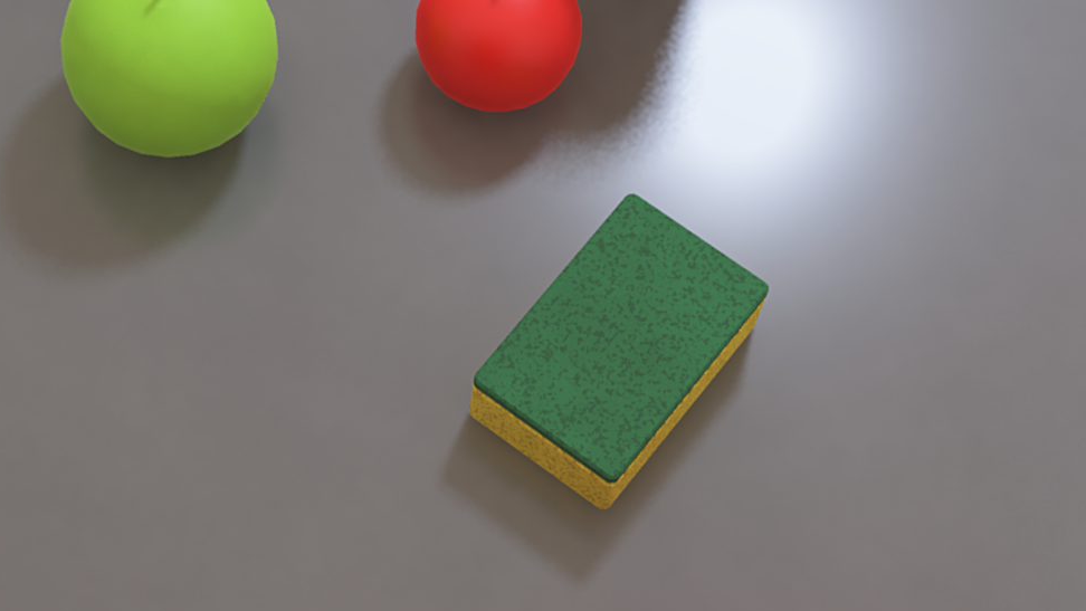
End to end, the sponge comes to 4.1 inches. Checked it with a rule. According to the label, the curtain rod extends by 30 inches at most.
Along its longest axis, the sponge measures 4.1 inches.
